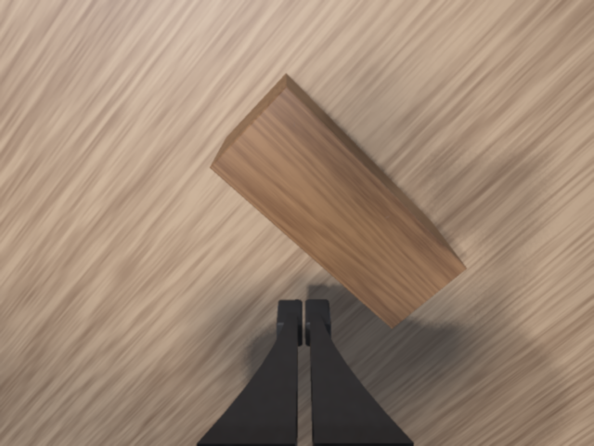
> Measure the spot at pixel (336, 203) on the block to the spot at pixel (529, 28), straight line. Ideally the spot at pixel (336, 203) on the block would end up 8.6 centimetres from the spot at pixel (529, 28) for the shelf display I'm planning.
Approx. 10.9 centimetres
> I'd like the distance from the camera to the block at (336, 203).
Approx. 16.2 centimetres
